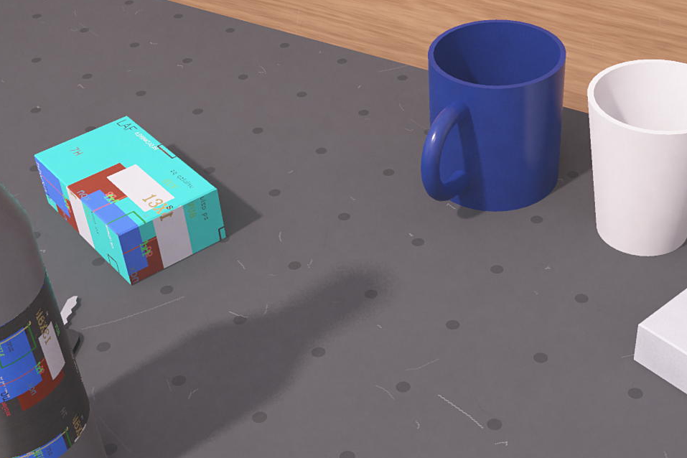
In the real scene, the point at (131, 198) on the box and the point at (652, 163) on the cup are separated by 27.1 centimeters, point to point.
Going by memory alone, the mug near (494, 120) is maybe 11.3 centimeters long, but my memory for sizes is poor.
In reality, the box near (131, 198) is 6.7 centimeters wide.
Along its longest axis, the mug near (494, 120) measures 10.9 centimeters.
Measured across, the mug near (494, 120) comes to 7.3 centimeters.
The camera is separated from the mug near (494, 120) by 58.4 centimeters.
